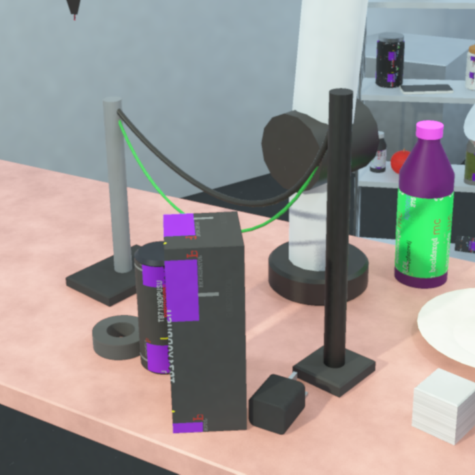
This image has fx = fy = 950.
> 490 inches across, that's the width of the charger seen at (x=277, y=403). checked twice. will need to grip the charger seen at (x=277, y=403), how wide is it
490 inches can't be right. It looks like about 2.4 inches.
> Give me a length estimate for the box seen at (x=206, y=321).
8.2 inches
